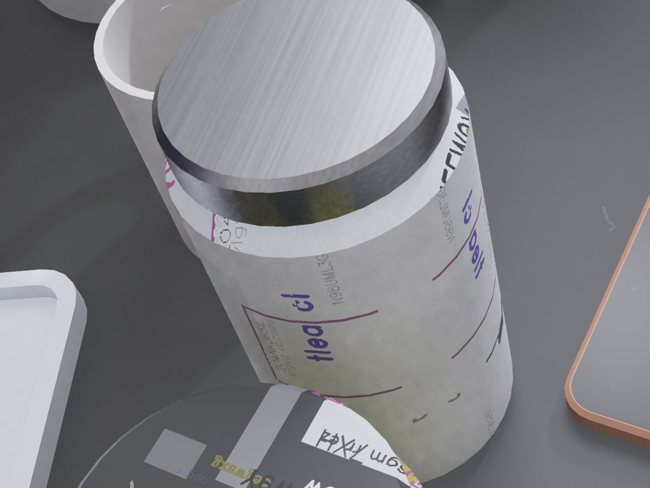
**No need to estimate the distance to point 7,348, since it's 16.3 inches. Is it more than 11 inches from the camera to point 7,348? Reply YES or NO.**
YES

